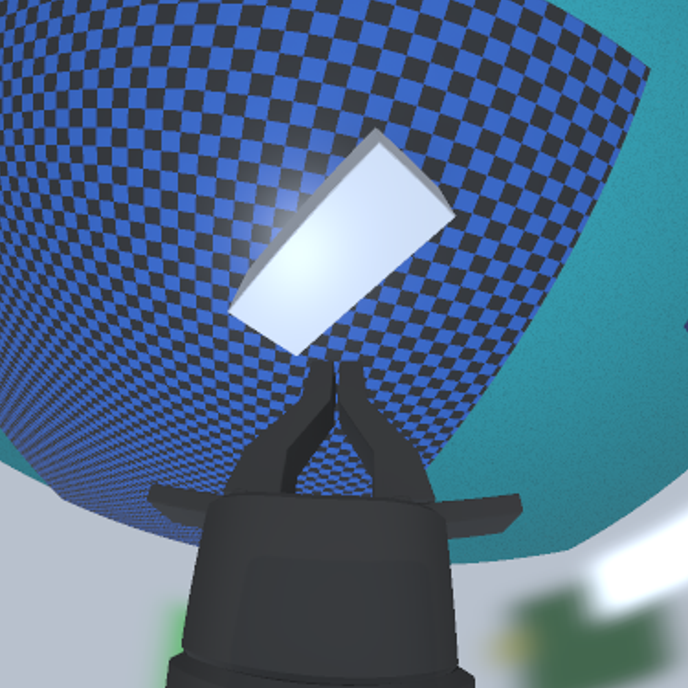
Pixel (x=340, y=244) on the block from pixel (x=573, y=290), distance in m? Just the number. 1.413
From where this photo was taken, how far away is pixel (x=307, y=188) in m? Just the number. 0.194
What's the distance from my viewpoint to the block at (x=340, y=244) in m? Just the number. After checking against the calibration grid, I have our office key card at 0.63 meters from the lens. 0.169
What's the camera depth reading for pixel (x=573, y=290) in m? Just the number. 1.234
